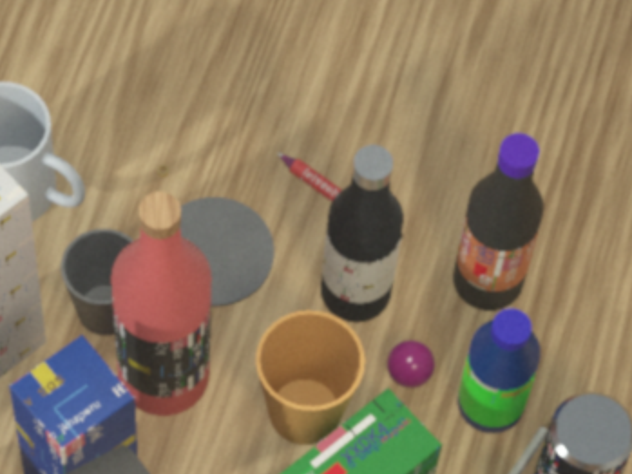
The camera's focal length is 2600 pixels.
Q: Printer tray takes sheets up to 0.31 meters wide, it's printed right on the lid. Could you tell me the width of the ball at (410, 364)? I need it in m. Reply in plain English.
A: Roughly 0.04 meters.
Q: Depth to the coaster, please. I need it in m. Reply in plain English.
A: It's 2.19 meters away.
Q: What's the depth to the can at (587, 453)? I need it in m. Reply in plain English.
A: I'd estimate 1.99 meters.
